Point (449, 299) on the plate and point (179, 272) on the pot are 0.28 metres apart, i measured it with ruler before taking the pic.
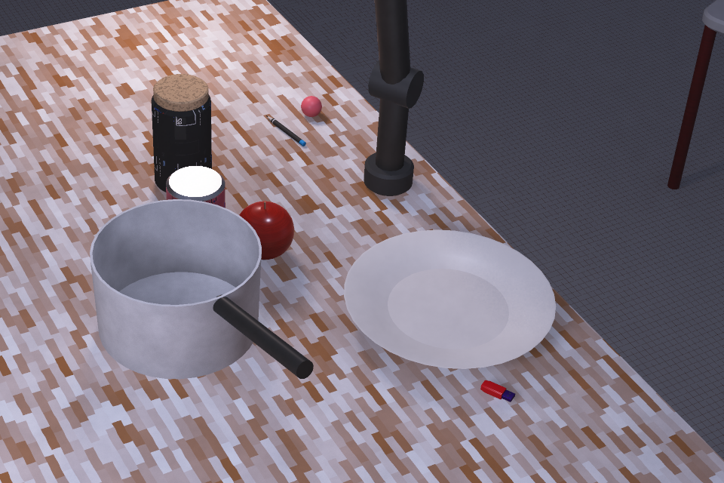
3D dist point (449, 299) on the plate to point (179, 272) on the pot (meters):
0.28
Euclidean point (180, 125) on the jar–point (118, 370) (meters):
0.29
